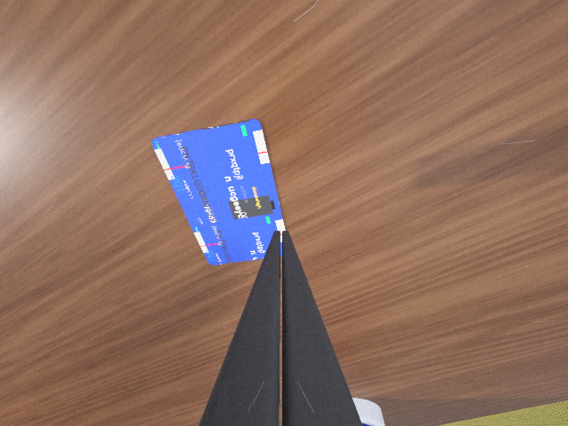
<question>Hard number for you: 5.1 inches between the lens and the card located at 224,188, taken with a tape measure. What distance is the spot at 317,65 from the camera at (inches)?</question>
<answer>4 inches.</answer>
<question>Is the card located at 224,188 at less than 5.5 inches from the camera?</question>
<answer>Yes.</answer>
